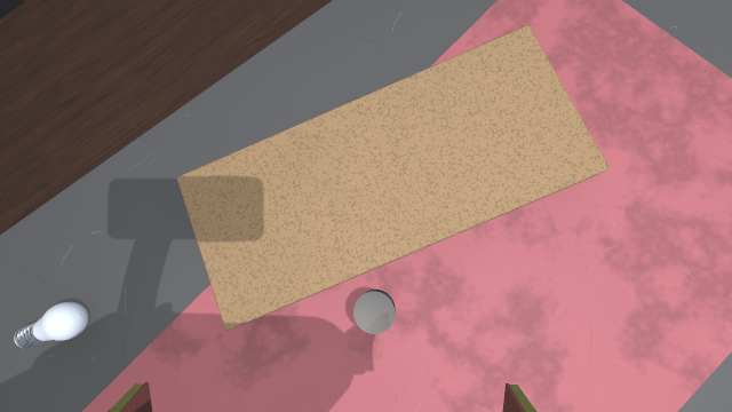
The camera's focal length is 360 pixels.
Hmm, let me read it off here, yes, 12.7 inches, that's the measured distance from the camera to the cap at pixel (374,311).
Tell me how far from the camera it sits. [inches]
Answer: 12.7
